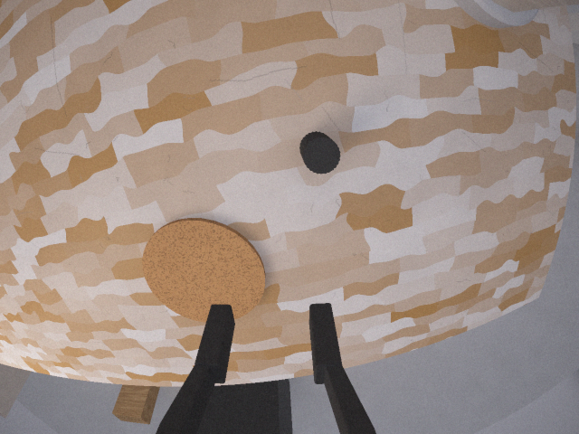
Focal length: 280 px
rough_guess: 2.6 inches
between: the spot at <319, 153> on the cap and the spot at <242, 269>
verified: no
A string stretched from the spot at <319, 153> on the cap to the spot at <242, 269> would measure 3.8 inches.
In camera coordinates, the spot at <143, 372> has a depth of 9.9 inches.
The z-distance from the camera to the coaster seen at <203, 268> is 7.4 inches.
